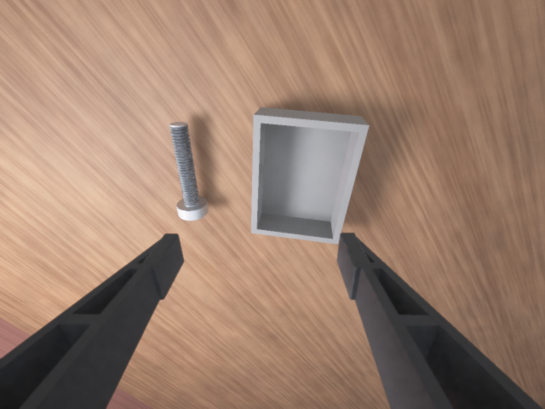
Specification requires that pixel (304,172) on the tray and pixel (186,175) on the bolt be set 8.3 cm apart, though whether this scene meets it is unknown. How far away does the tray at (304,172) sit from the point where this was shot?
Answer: ~23.3 cm
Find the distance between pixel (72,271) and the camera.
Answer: ~36.3 cm
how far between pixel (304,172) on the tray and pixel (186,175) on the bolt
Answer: ~11.1 cm
